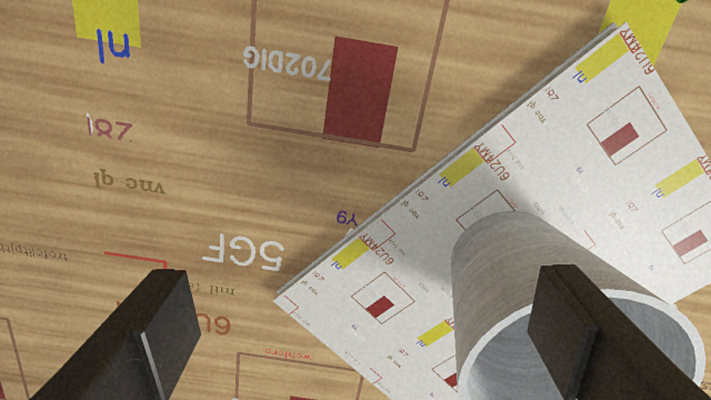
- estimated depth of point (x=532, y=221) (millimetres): 190
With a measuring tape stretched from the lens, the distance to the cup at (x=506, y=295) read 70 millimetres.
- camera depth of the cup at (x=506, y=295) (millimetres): 70
